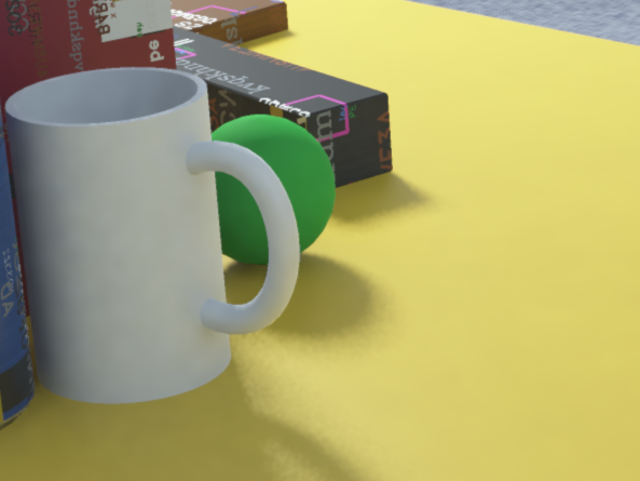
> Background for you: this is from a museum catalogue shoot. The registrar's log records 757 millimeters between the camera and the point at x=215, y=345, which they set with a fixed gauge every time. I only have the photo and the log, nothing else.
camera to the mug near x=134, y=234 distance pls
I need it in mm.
Depth: 725 millimeters.
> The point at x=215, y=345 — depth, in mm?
It's 757 millimeters away.
